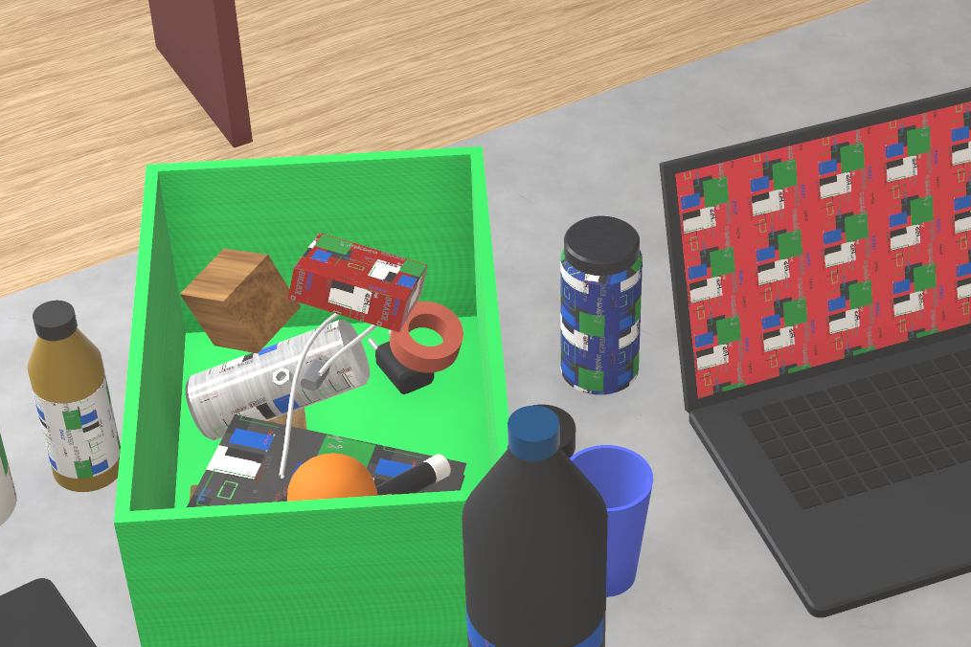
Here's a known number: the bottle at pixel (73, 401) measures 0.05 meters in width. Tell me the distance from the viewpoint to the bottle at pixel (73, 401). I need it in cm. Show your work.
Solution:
Physical size ≈ 5.0 cm (your figure)
Opposite edges: (35, 404), (107, 387)
Size in pixels = √((107 - 35)² + (404 - 387)²) = 74 px
Focal length ≈ 2080 px
Depth = focal length × physical size / size in pixels = 2080 × 5.0 / 74 = 140.5 cm
